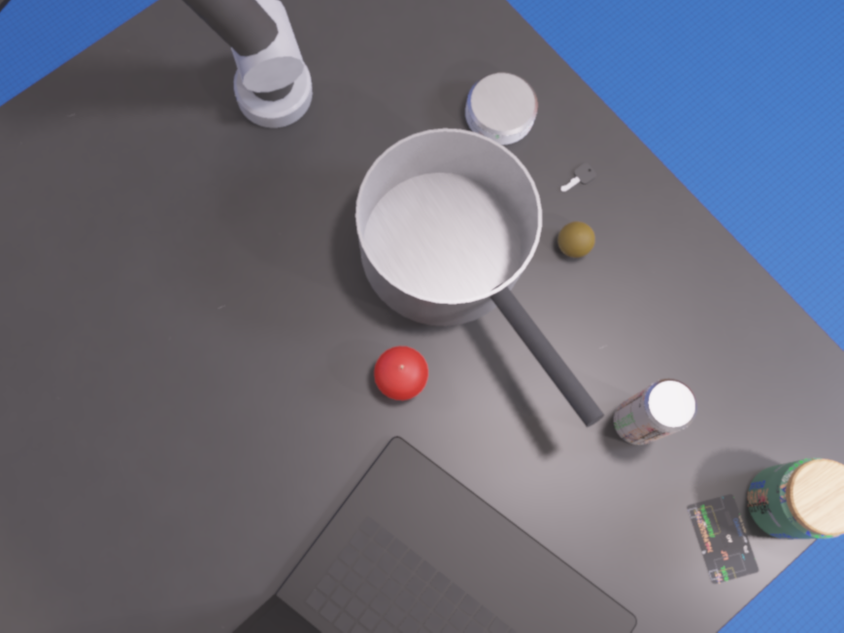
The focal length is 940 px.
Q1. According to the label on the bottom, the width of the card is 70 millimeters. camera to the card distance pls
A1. 1383 millimeters

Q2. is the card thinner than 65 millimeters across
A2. no

